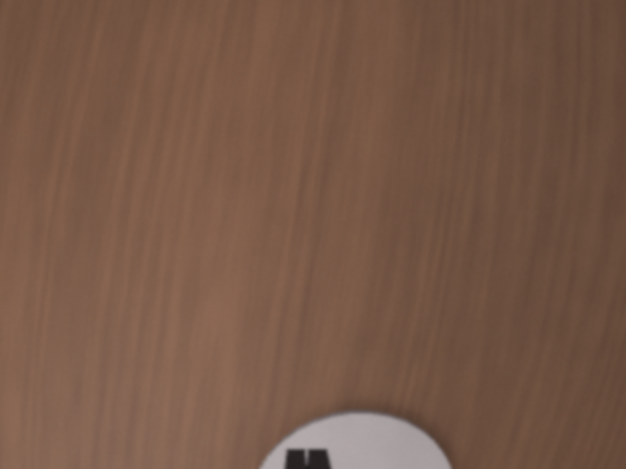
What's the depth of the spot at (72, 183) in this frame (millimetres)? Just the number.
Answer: 190
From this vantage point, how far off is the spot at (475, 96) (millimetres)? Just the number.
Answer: 191
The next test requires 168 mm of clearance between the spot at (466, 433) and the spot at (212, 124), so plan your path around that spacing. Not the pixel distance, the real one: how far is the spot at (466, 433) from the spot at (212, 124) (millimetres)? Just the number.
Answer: 161
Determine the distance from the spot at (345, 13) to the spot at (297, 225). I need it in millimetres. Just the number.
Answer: 88
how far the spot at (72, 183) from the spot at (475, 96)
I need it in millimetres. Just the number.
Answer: 166
